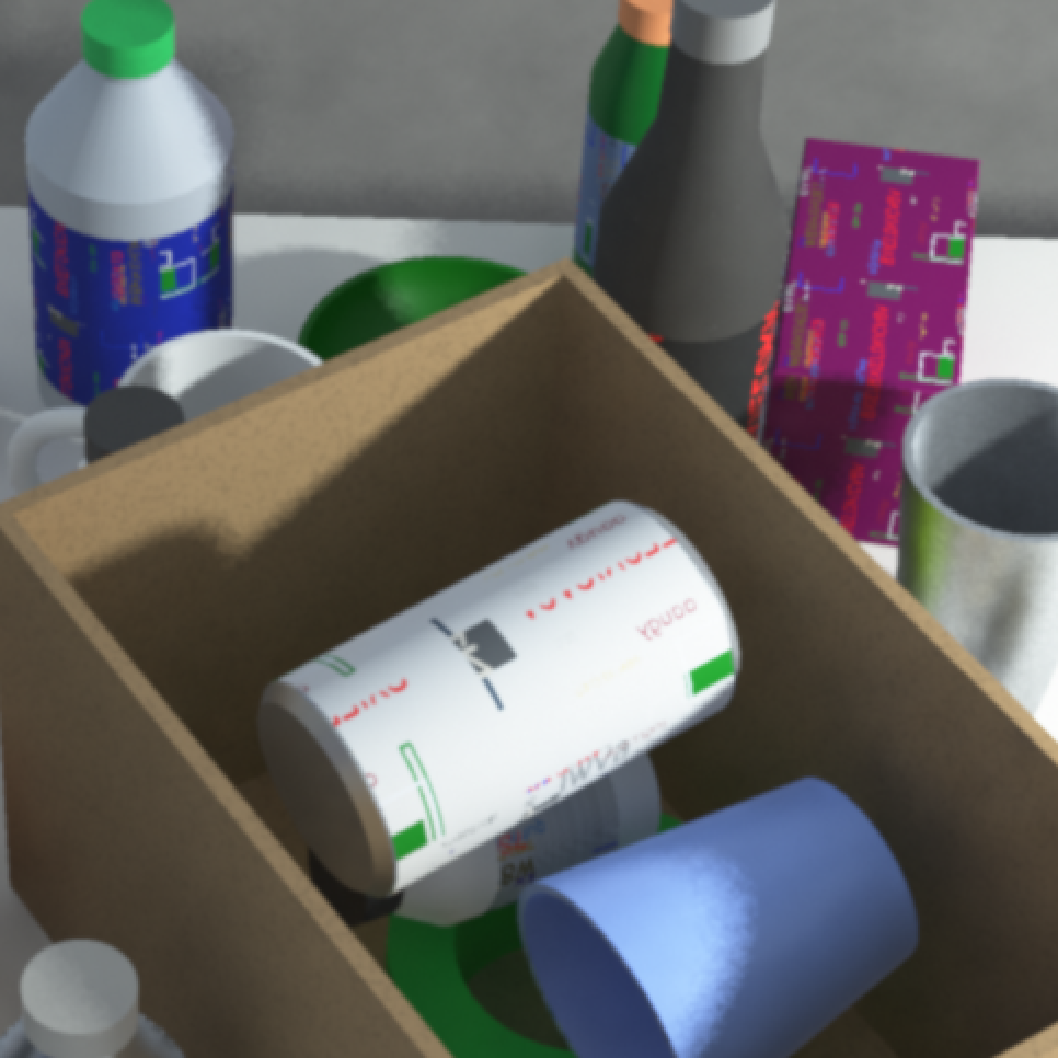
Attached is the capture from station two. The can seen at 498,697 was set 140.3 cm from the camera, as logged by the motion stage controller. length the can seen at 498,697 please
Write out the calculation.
Distance from the camera ≈ 140.3 cm (as stated)
Edge pixels: (288, 812), (713, 580)
Size in the image = sqrt((713 - 288)^2 + (812 - 580)^2) = 484 px
Focal length ≈ 3650 px
Actual size = distance from the camera * size in the image / focal length = 140.3 * 484 / 3650 = 18.6 cm
